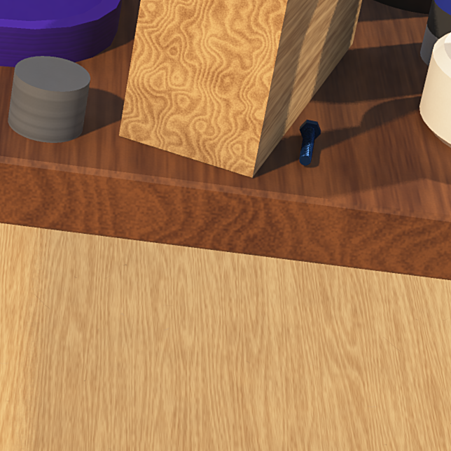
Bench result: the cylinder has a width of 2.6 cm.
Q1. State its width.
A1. 2.6 cm.

